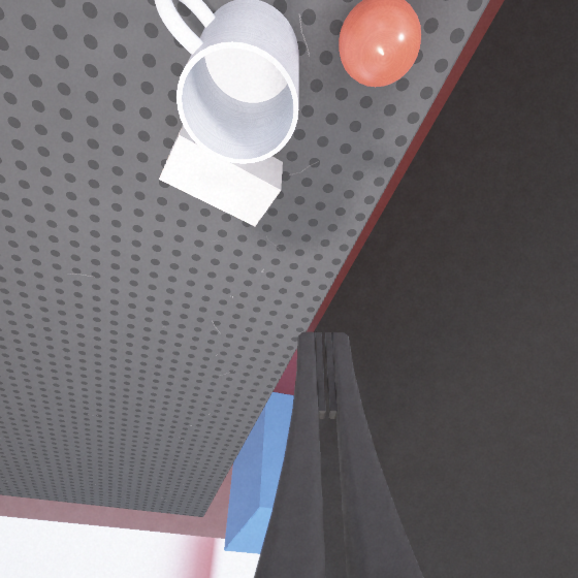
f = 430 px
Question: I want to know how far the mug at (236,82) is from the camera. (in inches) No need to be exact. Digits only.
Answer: 14

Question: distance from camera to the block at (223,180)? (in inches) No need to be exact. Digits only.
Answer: 14

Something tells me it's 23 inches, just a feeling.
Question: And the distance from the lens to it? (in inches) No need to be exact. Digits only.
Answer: 14

